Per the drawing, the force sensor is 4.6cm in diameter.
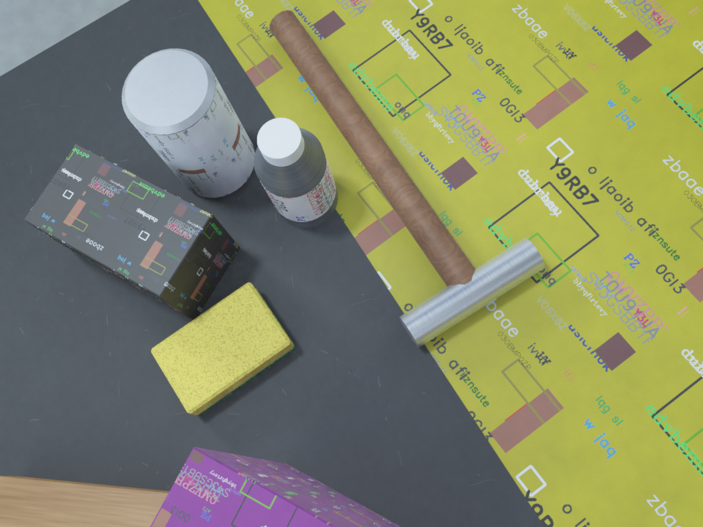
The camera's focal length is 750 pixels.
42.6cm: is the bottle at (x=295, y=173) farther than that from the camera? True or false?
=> True
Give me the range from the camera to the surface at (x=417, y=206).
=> 56.5cm
